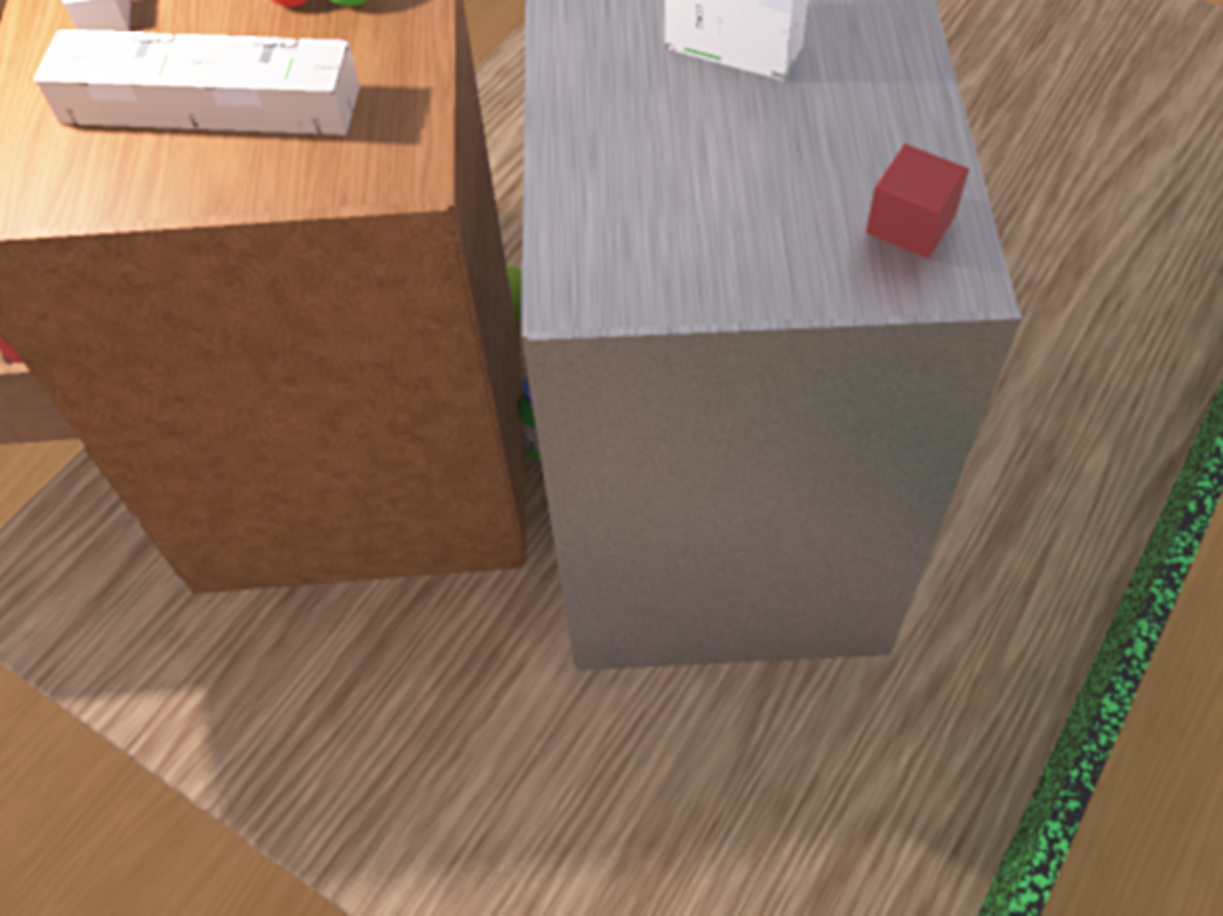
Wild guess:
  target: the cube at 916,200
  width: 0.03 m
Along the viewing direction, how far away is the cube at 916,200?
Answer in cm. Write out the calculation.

Actual size: about 4.8 cm
Endpoints: (876, 183), (953, 215)
Size in pixels = sqrt((953 - 876)^2 + (215 - 183)^2) = 83 px
Focal length: about 1240 px
Depth = focal length * actual size / size in pixels = 1240 * 4.8 / 83 = 71.7 cm
